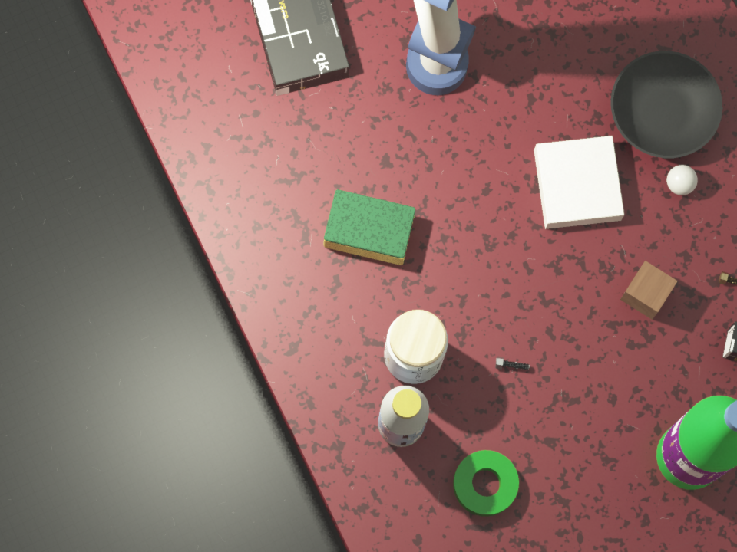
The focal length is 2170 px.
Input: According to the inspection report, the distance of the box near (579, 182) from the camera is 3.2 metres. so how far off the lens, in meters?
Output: 3.2 metres.
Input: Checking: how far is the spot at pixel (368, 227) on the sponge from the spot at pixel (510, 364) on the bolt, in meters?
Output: 0.29 metres.
